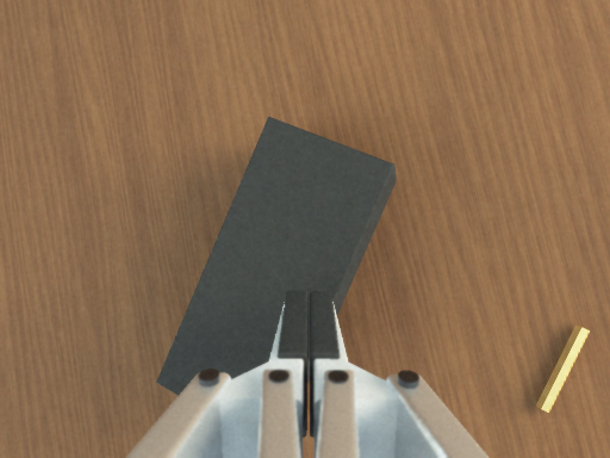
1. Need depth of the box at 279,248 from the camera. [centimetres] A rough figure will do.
Seen from the camera, the box at 279,248 lies at a depth of 16 cm.
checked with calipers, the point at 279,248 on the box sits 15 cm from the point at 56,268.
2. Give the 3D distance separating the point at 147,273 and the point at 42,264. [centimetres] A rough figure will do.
The straight-line distance between the point at 147,273 and the point at 42,264 is 7 cm.
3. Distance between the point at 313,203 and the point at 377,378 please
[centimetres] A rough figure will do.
The Euclidean distance from the point at 313,203 to the point at 377,378 measures 8 cm.
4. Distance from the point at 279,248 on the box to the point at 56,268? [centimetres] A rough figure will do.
The point at 279,248 on the box and the point at 56,268 are 15 cm apart.
